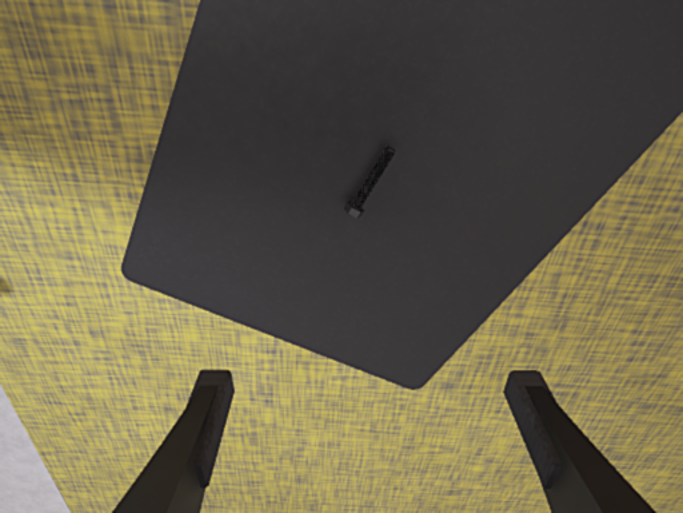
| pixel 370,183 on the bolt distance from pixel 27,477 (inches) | 85 |
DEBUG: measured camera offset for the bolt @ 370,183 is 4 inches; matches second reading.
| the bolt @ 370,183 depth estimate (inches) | 4 |
